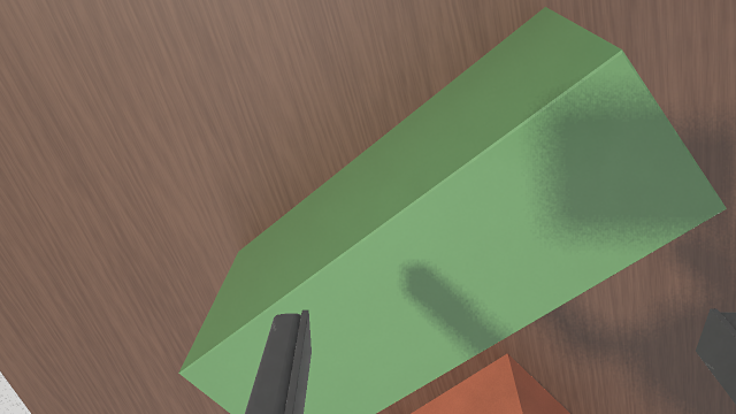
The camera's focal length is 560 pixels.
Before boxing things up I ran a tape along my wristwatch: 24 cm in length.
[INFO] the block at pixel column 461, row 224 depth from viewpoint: 16 cm
